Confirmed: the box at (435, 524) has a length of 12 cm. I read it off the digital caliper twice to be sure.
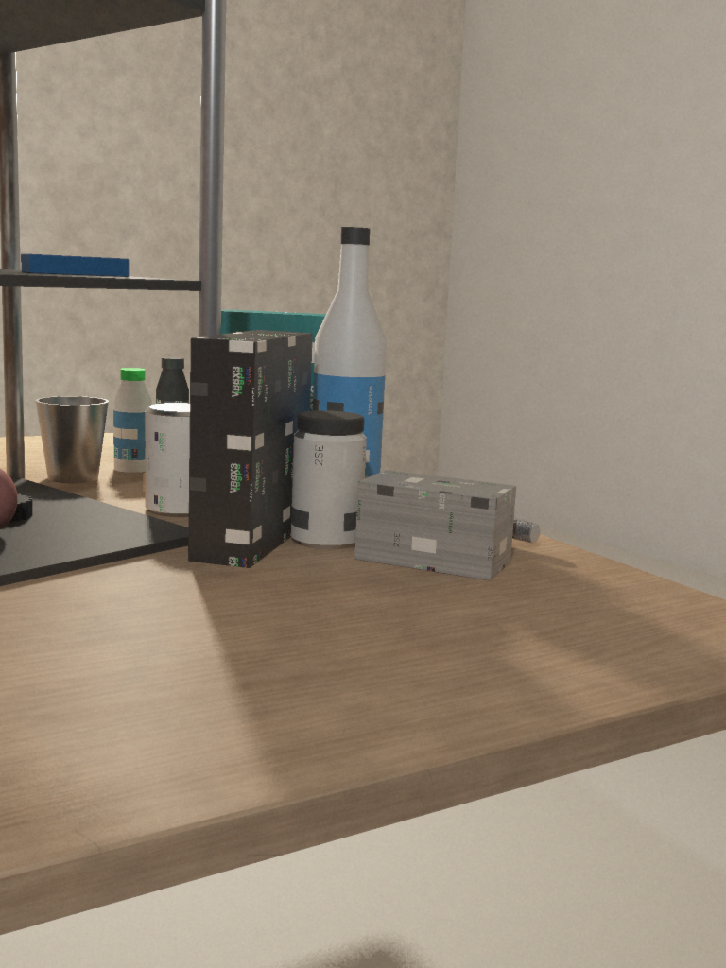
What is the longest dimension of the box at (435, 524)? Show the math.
Physical size = 12.0 cm, as given
Answer: 12.0 cm
